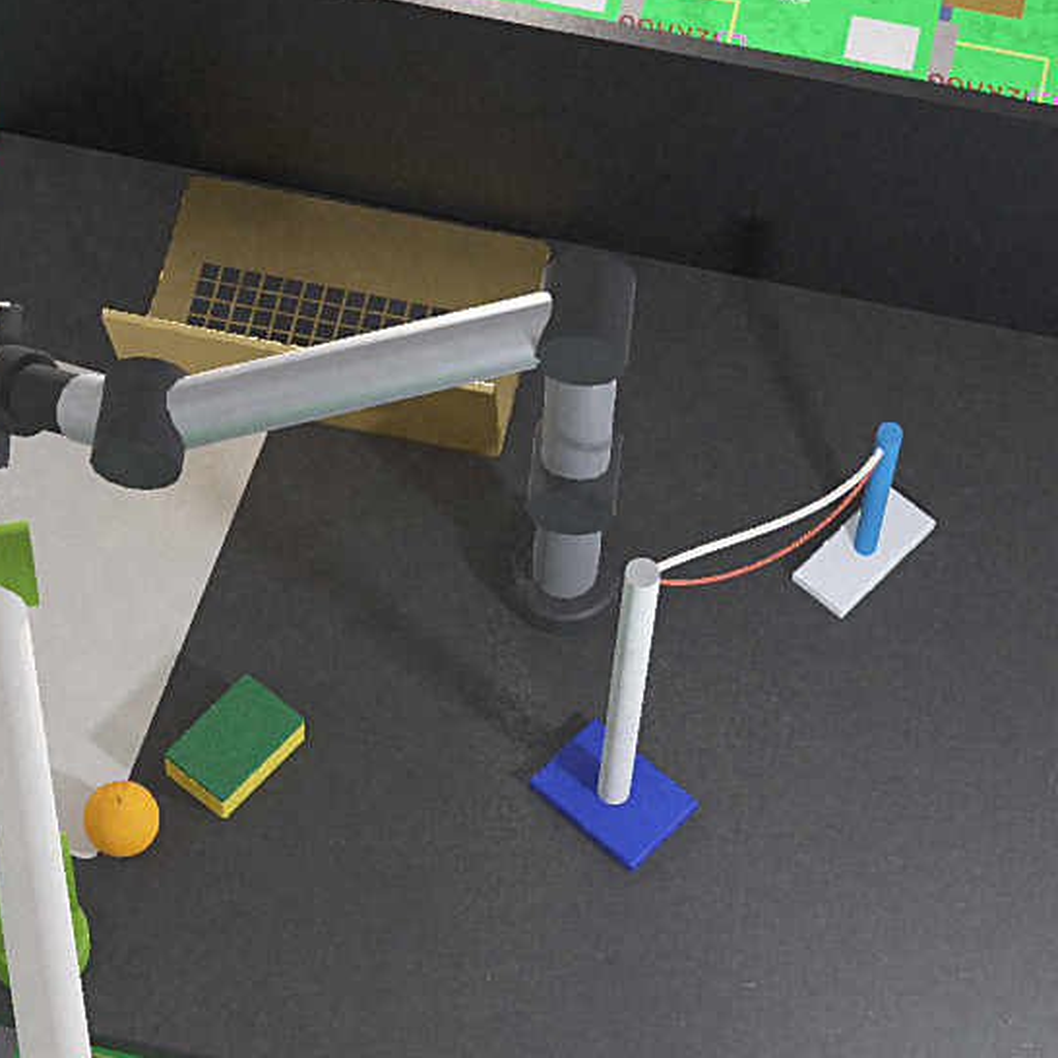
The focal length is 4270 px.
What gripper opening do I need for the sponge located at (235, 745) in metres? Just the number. 0.07
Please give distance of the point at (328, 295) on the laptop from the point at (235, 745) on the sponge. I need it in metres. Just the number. 0.47
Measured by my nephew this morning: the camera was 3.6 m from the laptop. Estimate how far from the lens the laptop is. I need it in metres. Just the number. 3.6
